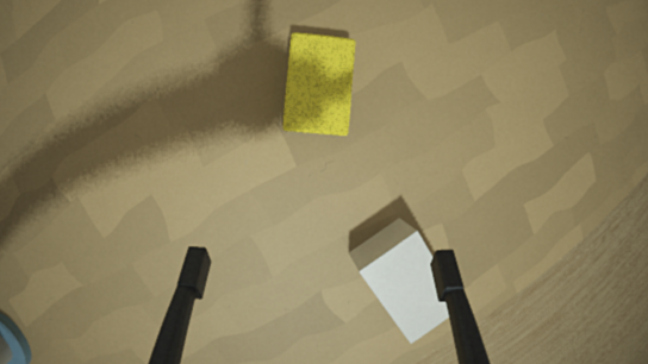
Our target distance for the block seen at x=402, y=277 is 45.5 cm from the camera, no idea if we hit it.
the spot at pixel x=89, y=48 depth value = 27.9 cm
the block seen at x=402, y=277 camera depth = 30 cm
